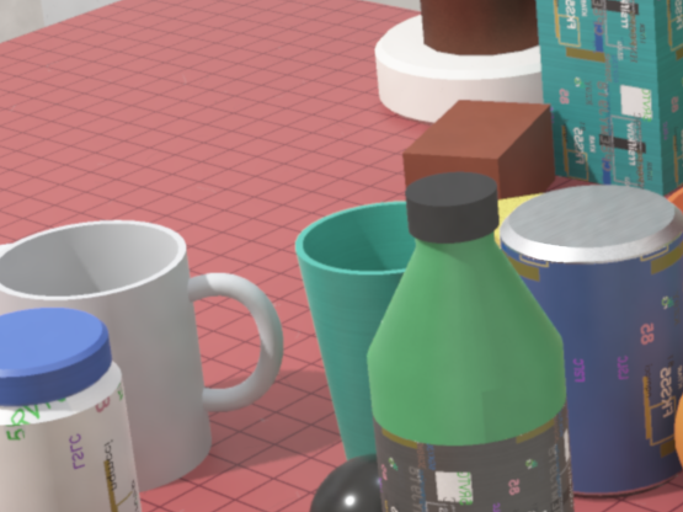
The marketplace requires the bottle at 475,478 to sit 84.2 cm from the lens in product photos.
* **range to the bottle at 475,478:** 80.3 cm
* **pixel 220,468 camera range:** 104.9 cm
